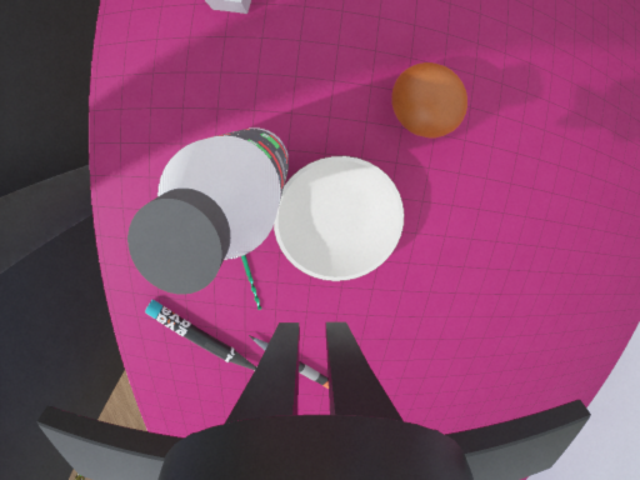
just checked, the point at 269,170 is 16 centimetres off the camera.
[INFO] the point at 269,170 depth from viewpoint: 16 centimetres.
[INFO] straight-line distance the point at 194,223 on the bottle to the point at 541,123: 37 centimetres.
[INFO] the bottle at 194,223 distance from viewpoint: 10 centimetres.
